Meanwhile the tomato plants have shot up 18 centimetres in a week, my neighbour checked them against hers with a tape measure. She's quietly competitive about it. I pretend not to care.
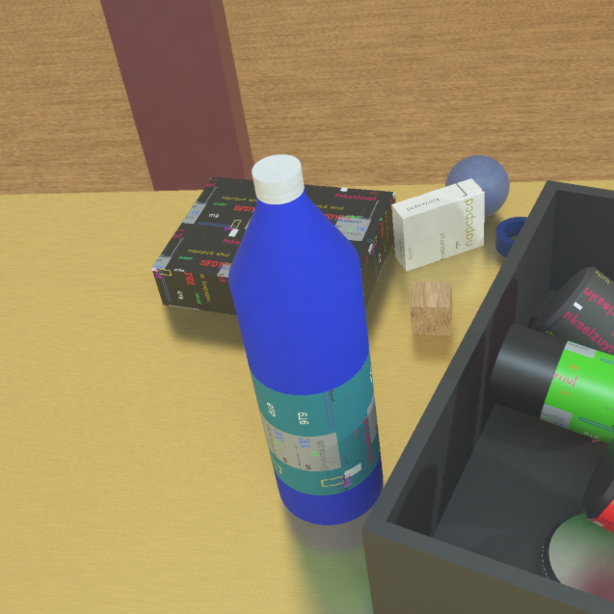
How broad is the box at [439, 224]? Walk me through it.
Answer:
Depth ≈ 91.7 cm
Edges: (394, 239), (483, 209)
Span in pixels = √((483 - 394)² + (239 - 209)²) = 94 px
Focal length ≈ 910 px
True span = depth · span in pixels / focal length = 91.7 · 94 / 910 = 9.5 cm
